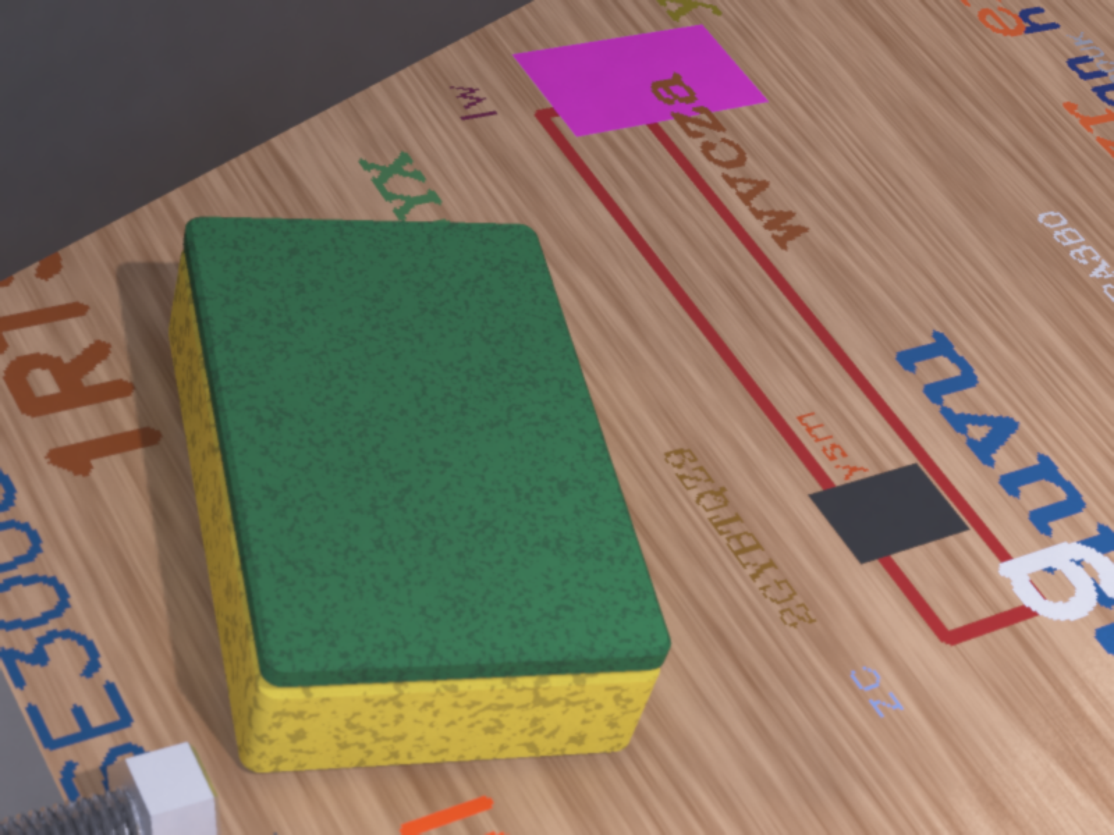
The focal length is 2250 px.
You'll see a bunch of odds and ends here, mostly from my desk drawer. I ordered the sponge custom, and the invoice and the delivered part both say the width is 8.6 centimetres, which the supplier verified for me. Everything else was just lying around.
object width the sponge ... 8.6 centimetres
